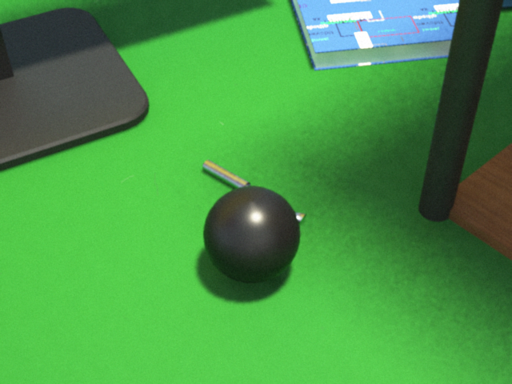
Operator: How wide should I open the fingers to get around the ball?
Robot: 55 mm
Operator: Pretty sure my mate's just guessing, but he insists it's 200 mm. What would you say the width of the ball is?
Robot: 55 mm
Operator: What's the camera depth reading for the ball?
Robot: 425 mm
